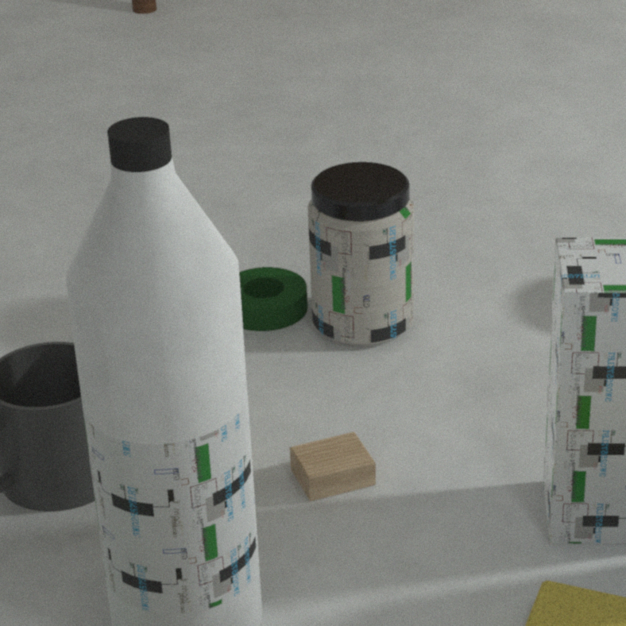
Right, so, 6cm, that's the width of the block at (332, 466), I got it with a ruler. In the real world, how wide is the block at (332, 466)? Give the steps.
Actual size = 6.0 cm, as given
Answer: 6.0 cm
